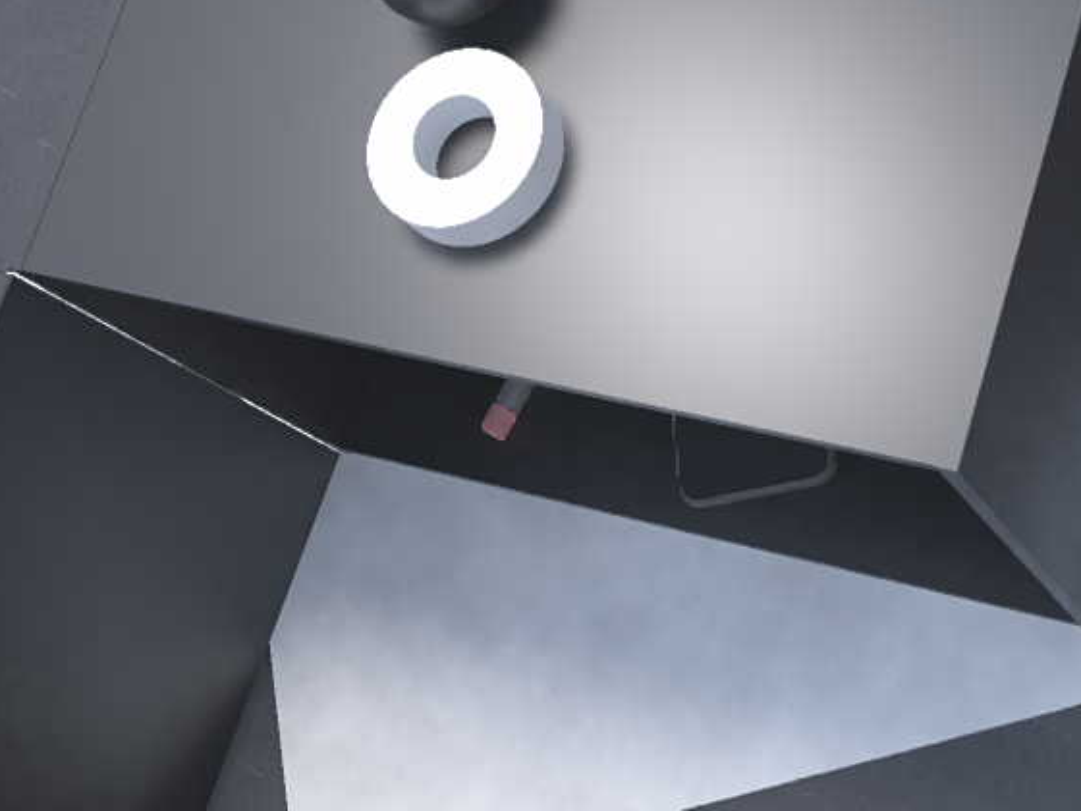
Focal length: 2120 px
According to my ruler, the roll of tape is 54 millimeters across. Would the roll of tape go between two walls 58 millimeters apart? yes
